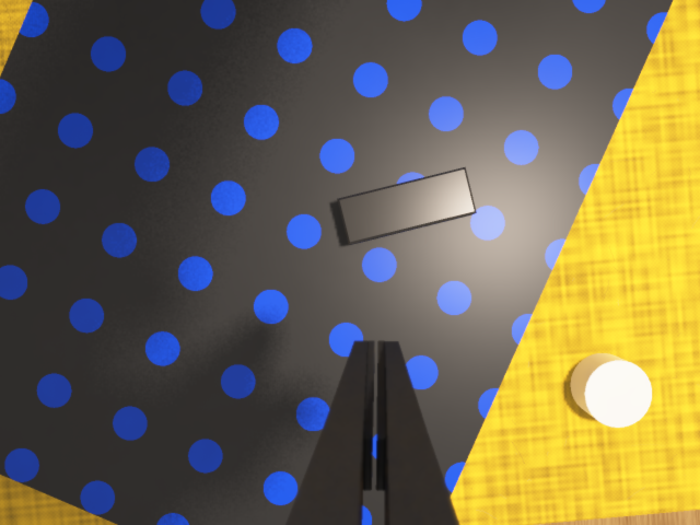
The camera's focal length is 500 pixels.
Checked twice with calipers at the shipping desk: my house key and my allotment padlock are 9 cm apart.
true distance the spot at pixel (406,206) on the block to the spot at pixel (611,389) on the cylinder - 15.3 cm
